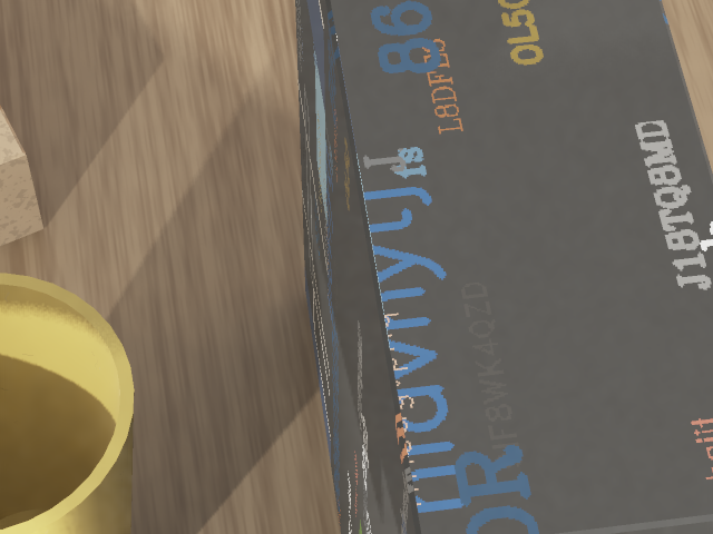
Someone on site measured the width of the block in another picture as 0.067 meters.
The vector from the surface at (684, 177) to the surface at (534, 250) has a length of 0.031 meters.
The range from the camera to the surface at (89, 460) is 0.476 meters.
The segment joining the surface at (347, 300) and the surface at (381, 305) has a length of 0.069 meters.
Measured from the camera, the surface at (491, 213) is 0.325 meters away.
